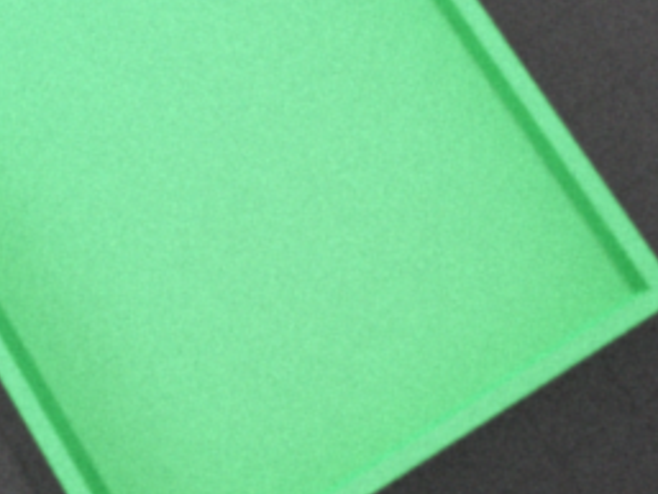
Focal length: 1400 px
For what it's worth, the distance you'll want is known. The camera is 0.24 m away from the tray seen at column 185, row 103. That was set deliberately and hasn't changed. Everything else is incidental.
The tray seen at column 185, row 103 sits 0.24 m from the camera.
